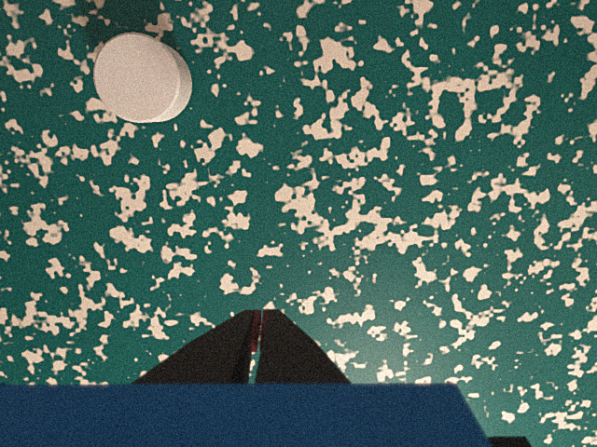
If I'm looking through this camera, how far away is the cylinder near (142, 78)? 0.19 meters
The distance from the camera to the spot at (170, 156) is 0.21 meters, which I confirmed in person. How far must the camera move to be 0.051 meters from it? 0.159 meters
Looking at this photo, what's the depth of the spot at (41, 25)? 0.194 meters
